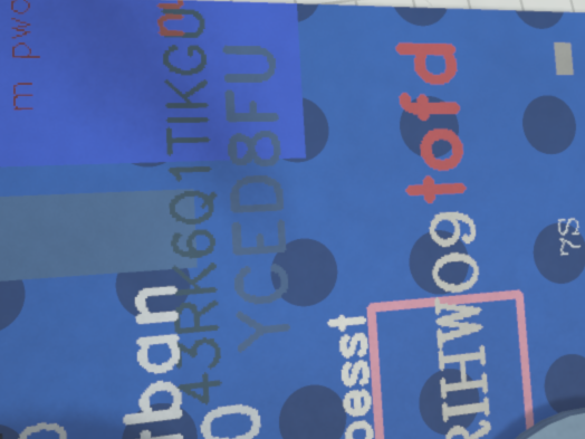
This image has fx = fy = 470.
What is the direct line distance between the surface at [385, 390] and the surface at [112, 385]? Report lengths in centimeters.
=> I get 8.6cm.
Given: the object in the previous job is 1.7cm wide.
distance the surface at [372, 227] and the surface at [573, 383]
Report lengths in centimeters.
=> They're about 9.3cm apart.
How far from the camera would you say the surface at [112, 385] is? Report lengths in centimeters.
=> It's roughly 14.6cm from the lens.
